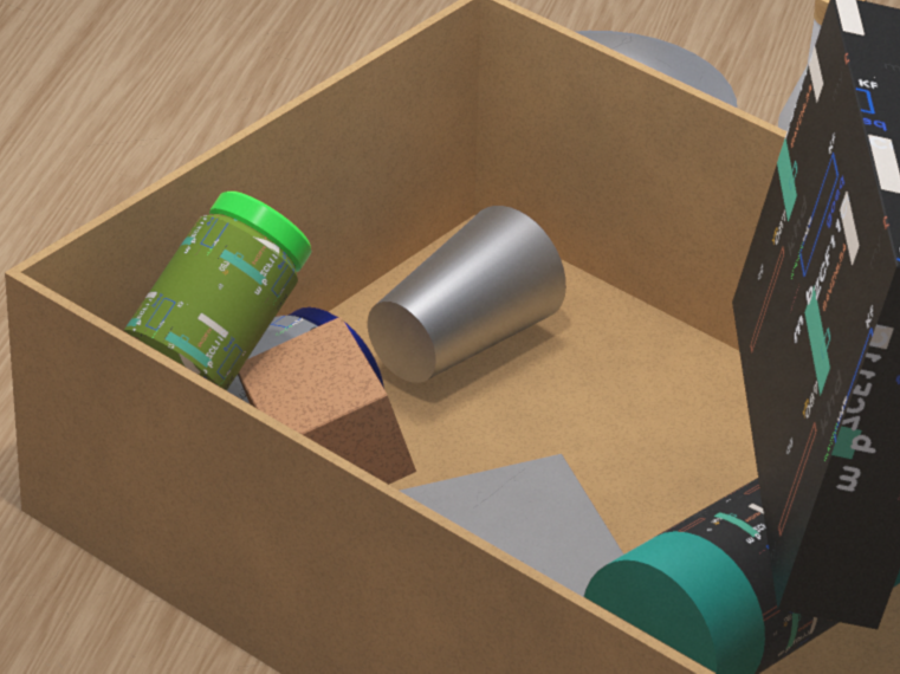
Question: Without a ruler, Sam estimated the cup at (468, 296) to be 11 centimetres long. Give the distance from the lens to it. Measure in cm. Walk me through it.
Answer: True size: about 12.5 cm
Endpoints: (370, 338), (552, 244)
Size in the image = sqrt((552 - 370)^2 + (338 - 244)^2) = 205 px
Focal length: about 3400 px
Depth = focal length * true size / size in the image = 3400 * 12.5 / 205 = 207.3 cm
